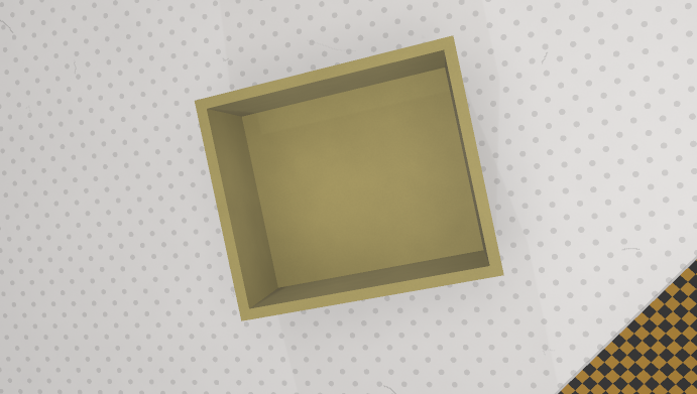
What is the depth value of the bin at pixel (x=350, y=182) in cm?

34.6

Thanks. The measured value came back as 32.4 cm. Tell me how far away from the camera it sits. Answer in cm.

32.4

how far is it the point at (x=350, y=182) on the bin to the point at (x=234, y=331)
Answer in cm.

10.3

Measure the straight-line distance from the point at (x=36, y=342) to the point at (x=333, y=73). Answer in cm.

23.9

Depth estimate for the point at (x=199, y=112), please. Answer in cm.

28.3

